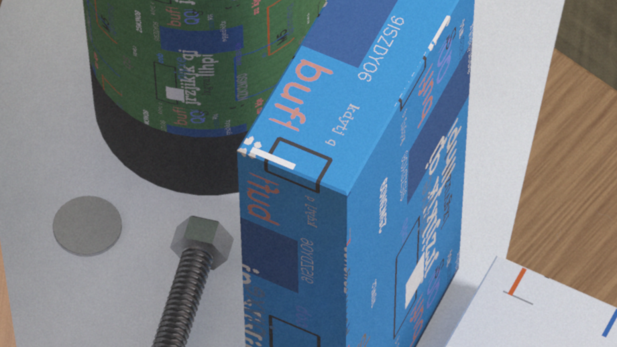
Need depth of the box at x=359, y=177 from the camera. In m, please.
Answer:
1.086 m.
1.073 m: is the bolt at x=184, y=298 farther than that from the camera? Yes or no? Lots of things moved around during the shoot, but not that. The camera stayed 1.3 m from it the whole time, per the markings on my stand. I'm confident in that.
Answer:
Yes.
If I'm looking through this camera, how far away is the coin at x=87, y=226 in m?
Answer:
1.332 m.
